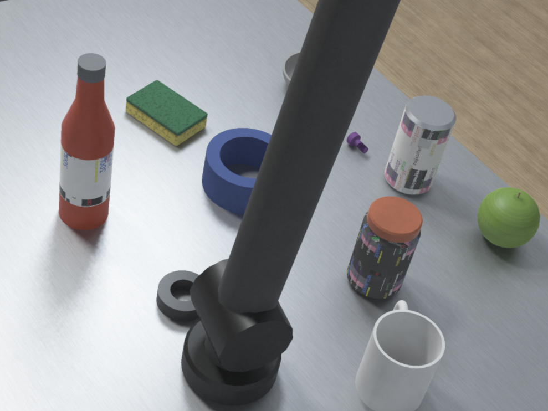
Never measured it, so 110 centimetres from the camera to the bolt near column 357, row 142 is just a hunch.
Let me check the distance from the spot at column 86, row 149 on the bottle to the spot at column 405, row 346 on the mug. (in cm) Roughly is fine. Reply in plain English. Close to 42 centimetres.
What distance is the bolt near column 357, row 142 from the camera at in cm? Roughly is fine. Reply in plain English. That's 146 centimetres.
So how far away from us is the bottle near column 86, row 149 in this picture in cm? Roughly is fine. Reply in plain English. Somewhere near 120 centimetres.
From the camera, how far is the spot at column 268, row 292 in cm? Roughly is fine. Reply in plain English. It's roughly 106 centimetres from the lens.
